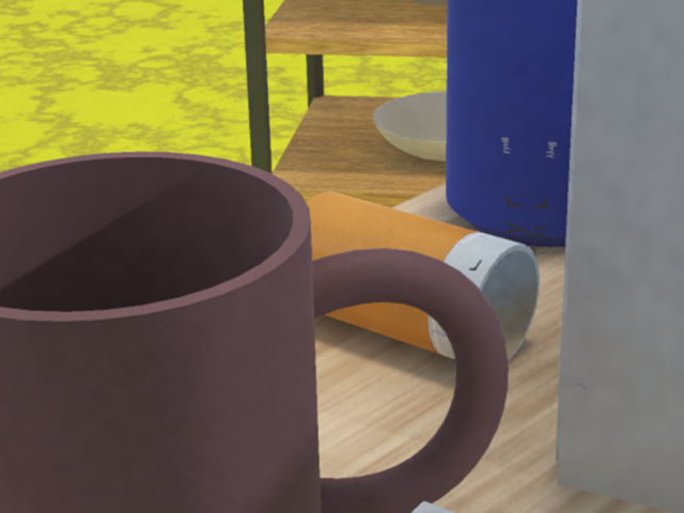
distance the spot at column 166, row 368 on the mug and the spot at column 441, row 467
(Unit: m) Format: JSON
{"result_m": 0.073}
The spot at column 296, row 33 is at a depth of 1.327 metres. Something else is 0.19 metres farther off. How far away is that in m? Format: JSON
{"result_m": 1.517}
